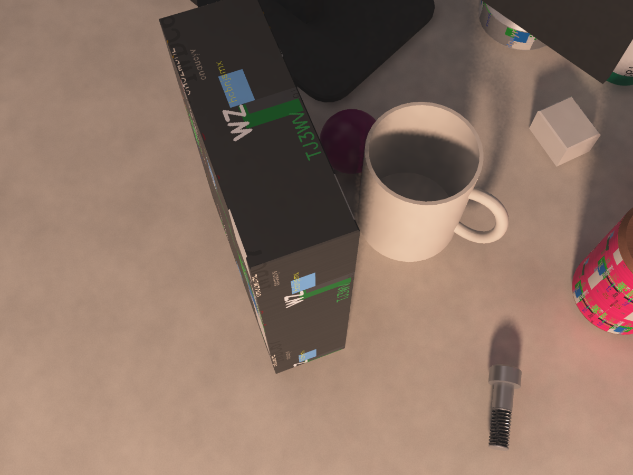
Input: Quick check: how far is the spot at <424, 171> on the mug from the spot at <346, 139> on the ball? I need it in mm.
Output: approx 82 millimetres
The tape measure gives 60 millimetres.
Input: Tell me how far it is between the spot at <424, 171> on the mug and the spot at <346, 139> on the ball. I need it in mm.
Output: Straight line: 60 millimetres.
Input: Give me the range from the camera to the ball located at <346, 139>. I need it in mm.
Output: 444 millimetres.
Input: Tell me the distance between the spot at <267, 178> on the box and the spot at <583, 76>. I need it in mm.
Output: Straight line: 322 millimetres.
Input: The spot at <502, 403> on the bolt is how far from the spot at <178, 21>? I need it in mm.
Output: Straight line: 265 millimetres.
